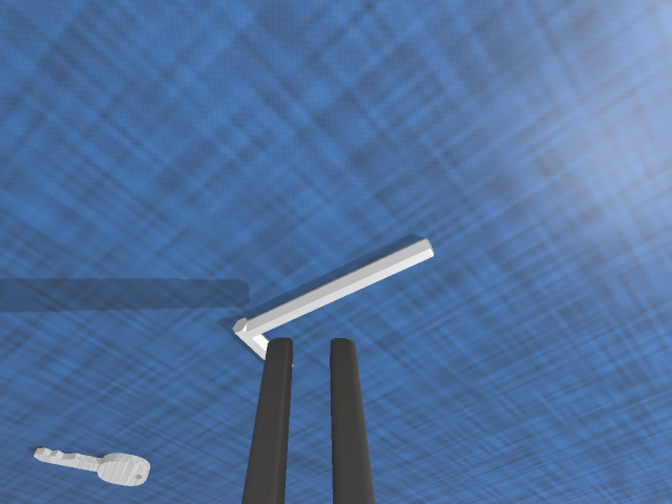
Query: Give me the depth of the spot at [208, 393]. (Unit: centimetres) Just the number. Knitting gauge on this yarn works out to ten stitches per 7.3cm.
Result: 16.6
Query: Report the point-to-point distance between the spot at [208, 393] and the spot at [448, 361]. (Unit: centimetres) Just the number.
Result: 8.5
